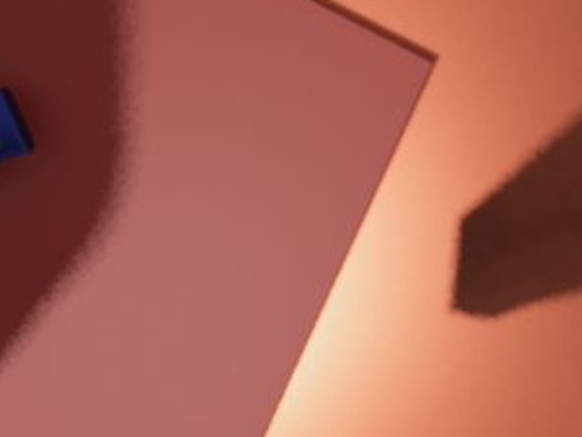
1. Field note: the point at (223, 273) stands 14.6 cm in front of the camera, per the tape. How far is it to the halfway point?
7.3 cm
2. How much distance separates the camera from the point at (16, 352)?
16.3 cm
